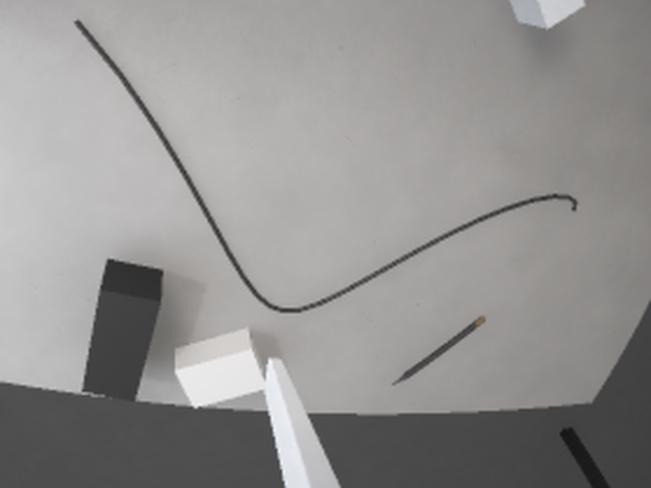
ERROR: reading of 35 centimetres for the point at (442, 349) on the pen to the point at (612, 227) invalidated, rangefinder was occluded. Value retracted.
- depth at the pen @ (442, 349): 52.5 centimetres
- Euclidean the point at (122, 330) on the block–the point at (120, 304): 2.4 centimetres
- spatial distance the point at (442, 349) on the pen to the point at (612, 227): 22 centimetres
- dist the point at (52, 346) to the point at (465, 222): 38 centimetres
